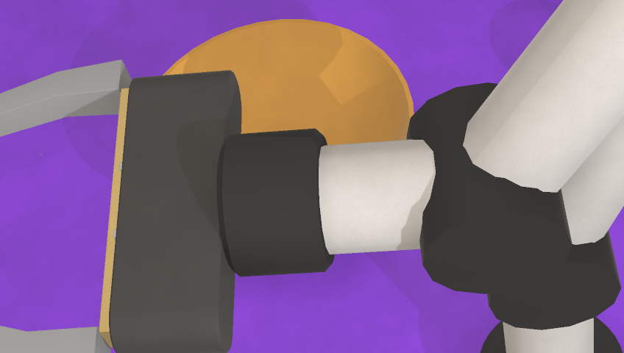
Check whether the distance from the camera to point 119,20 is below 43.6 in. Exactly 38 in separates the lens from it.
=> Yes
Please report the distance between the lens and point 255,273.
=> 22.4 in
